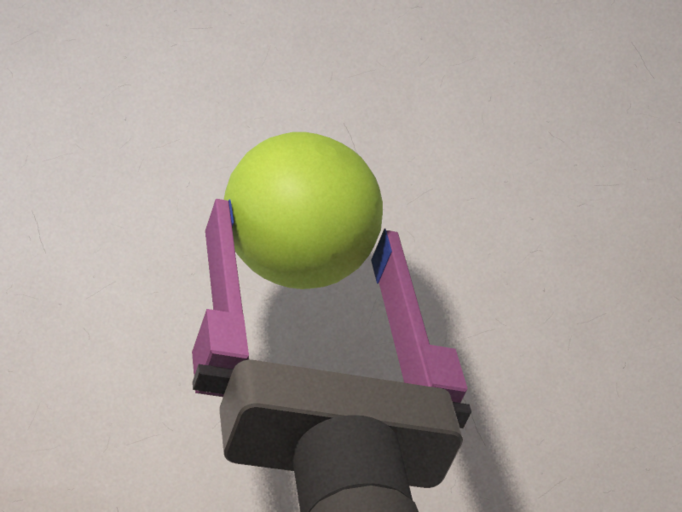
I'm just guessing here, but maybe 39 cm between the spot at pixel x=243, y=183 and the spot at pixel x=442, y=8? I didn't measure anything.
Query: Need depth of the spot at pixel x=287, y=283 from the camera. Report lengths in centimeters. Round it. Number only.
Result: 70
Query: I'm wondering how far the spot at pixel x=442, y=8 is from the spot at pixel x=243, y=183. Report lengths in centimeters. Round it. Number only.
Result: 30
